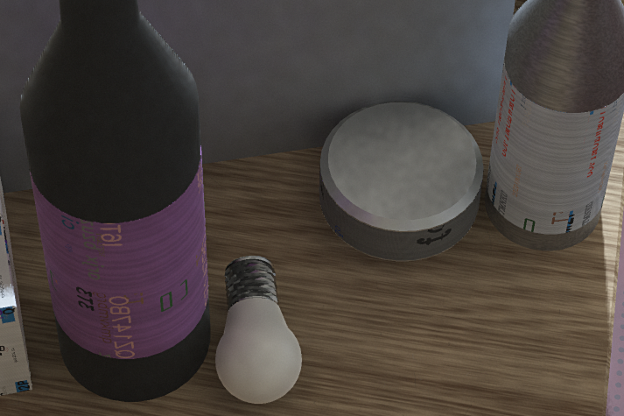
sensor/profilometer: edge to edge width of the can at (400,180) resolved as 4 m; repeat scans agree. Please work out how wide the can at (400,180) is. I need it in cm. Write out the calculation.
4 m can't be right, so I'll go by the picture.
Depth ≈ 95.9 cm
Edge pixels: (319, 181), (481, 181)
Span in the image = 481 − 319 = 162 px
Focal length ≈ 1860 px
True span = depth × span in the image / focal length = 95.9 × 162 / 1860 = 8.4 cm
